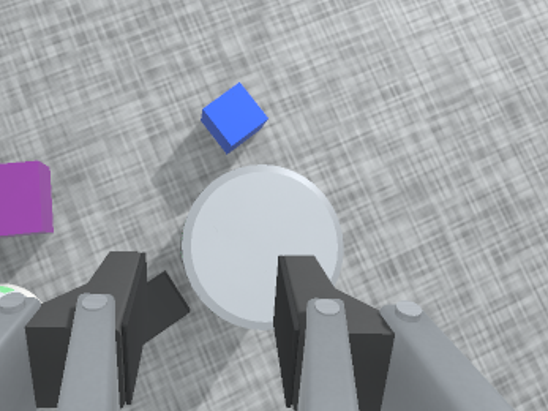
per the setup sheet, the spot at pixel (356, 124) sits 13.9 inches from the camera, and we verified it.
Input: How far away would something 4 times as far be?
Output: 55.6 inches.
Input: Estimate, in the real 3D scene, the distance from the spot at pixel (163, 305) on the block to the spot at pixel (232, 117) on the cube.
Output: 4.8 inches.
